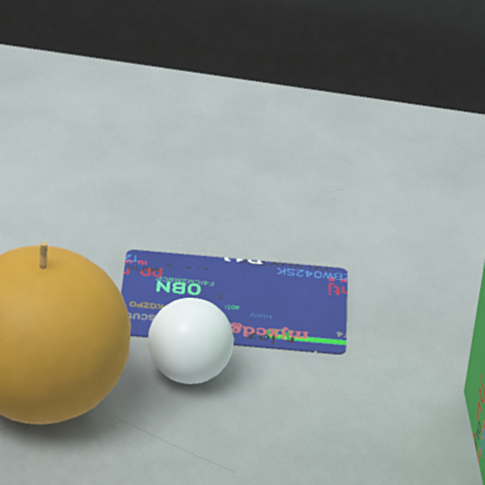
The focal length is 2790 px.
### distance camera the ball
39.4 inches

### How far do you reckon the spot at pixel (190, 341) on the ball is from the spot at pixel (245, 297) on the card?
2.7 inches

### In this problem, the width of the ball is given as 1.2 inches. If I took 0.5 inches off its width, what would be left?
0.7 inches

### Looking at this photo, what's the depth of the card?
41.6 inches

